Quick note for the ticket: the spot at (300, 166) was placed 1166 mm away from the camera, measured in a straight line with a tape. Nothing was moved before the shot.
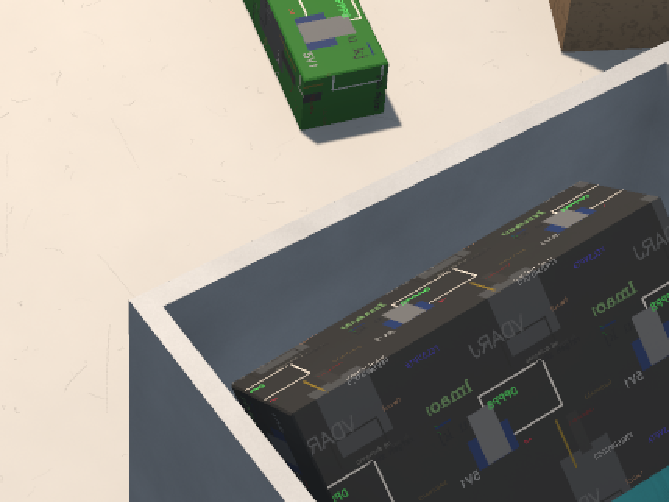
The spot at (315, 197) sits 1155 mm from the camera.
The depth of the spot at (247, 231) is 1139 mm.
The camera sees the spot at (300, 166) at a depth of 1166 mm.
